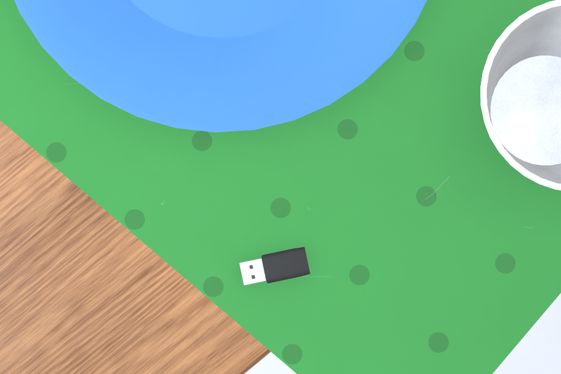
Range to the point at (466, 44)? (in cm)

approx. 83.9 cm

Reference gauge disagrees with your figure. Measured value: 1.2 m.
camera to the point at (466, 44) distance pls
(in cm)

120 cm

